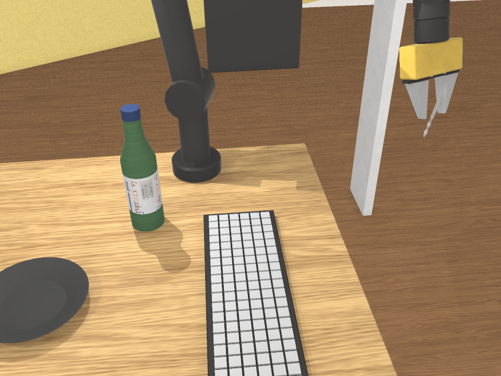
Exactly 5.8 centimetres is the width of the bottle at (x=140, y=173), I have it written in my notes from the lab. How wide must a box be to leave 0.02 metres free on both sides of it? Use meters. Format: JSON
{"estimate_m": 0.098}
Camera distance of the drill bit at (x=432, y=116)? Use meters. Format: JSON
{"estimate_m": 0.908}
